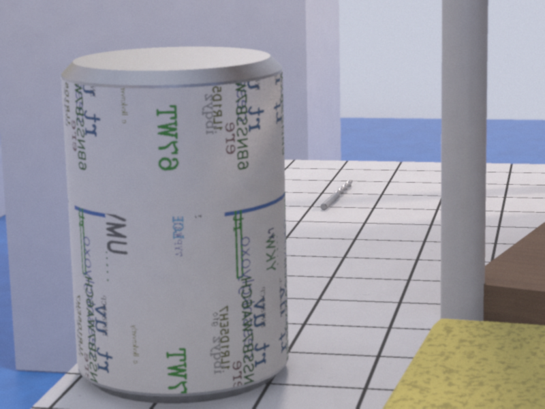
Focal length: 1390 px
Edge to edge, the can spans 7 cm.
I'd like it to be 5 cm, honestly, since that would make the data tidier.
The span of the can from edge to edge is 7 cm.
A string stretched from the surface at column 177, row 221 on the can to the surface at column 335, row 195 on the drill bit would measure 31 cm.
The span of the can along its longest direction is 12 cm.
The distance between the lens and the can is 44 cm.
